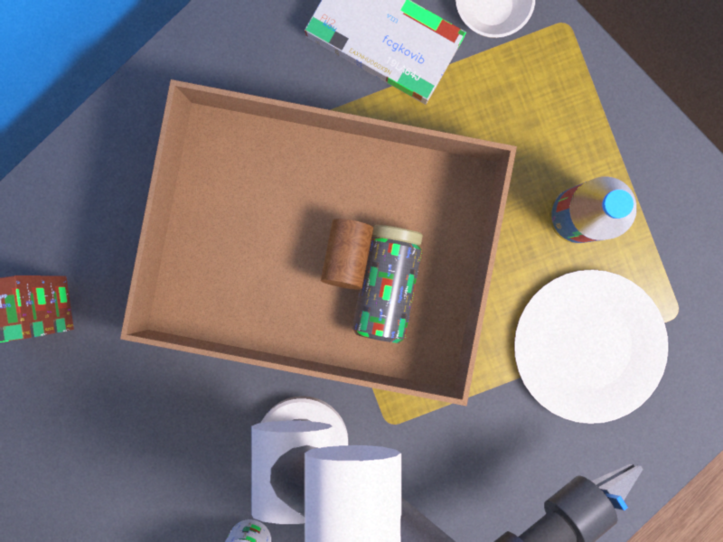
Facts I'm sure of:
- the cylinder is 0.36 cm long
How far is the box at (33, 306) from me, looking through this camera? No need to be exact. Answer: 115 cm from the camera.
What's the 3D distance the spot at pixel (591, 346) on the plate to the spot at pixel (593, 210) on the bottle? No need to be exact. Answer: Close to 24 cm.
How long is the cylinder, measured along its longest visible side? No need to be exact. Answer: It looks closer to 8 cm, so I'd double-check that 0.36 cm.
